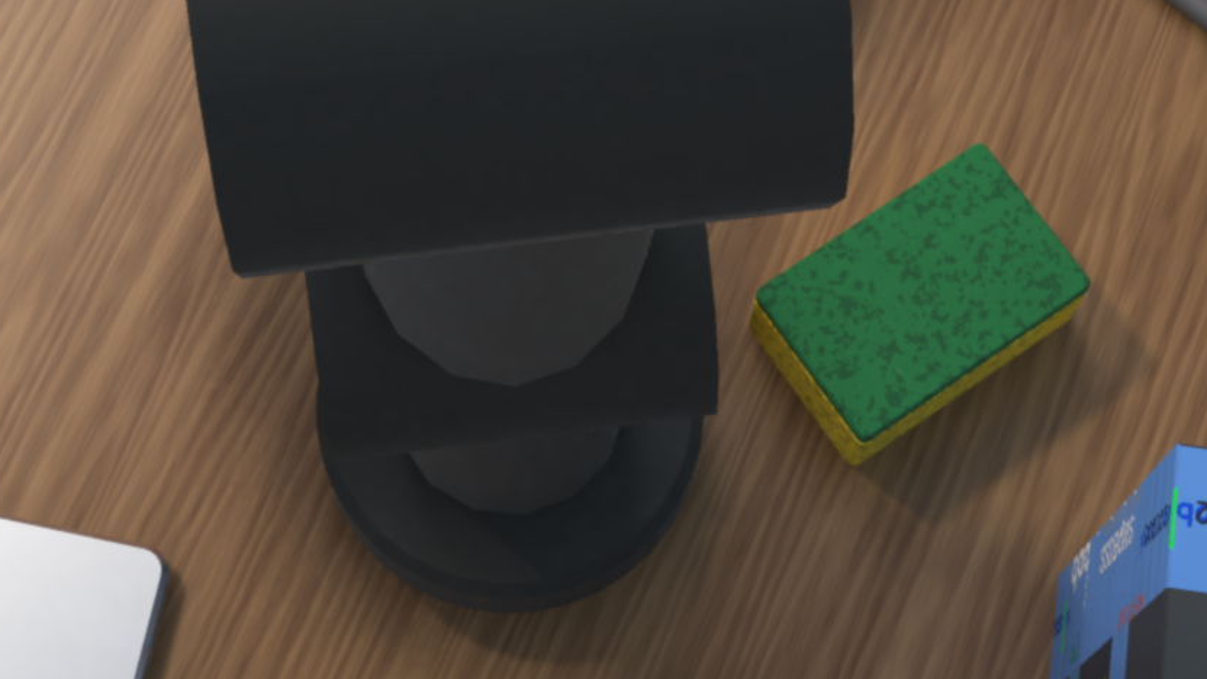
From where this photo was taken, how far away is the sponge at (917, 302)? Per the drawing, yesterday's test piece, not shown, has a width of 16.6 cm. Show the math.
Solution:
Actual size: about 6.5 cm
Edges: (861, 219), (974, 383)
Size in pixels = sqrt((974 - 861)^2 + (383 - 219)^2) = 199 px
Focal length: about 2860 px
Depth = focal length * actual size / size in pixels = 2860 * 6.5 / 199 = 93.4 cm
